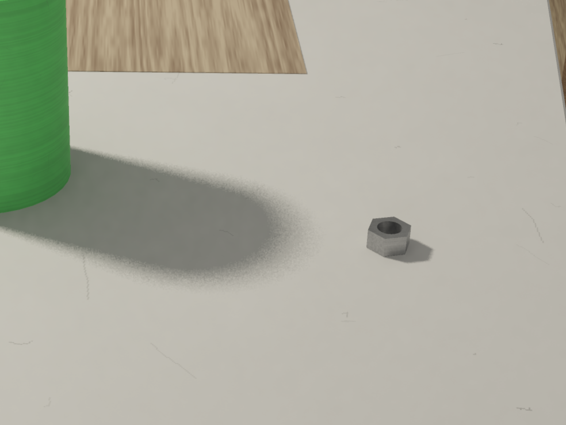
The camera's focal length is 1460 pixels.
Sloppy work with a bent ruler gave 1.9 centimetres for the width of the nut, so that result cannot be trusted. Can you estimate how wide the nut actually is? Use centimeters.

approx. 2 centimetres

